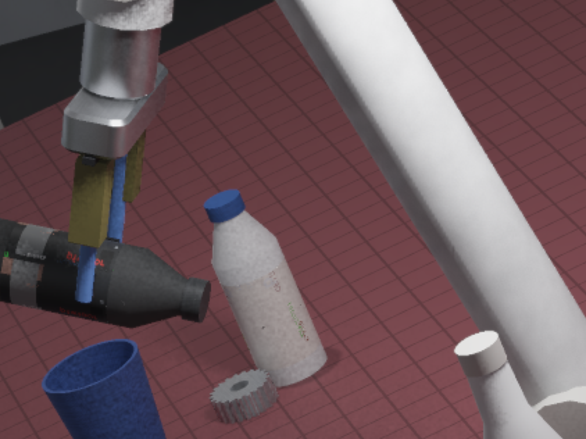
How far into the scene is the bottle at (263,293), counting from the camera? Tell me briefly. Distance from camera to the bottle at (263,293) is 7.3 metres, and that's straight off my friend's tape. Seen from the camera, the bottle at (263,293) lies at a depth of 7.3 metres.
